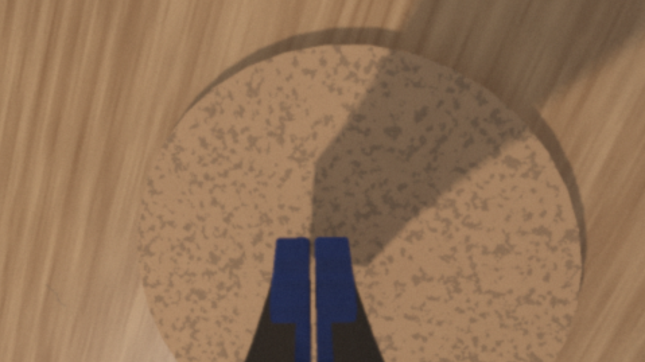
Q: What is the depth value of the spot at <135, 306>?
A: 15 cm
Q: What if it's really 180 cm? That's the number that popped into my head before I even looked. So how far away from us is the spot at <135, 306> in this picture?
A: 15 cm
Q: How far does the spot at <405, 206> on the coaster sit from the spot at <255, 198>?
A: 3.5 cm
